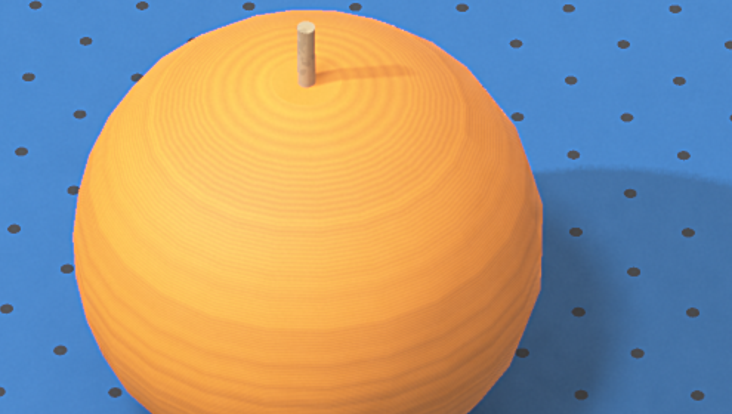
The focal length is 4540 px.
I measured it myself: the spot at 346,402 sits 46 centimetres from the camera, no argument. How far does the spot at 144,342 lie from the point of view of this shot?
around 46.3 centimetres
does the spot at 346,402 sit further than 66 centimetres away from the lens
no
